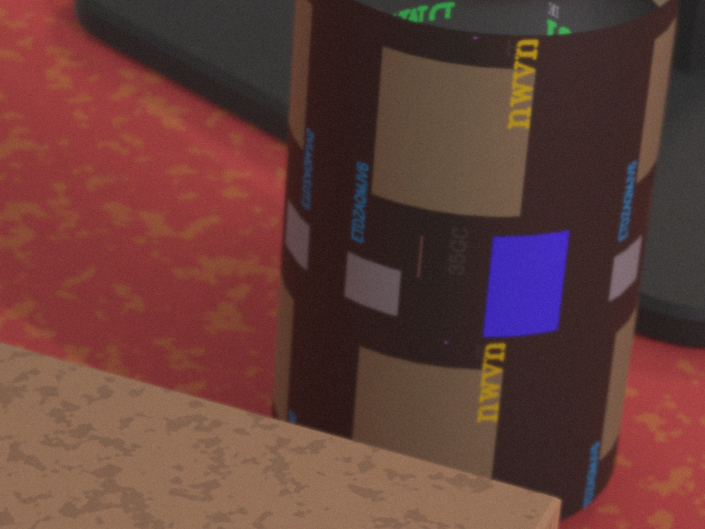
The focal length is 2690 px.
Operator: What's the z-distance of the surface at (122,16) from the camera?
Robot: around 652 millimetres
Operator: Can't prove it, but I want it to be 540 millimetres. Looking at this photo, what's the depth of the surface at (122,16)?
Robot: around 652 millimetres
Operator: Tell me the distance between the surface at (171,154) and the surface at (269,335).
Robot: around 80 millimetres
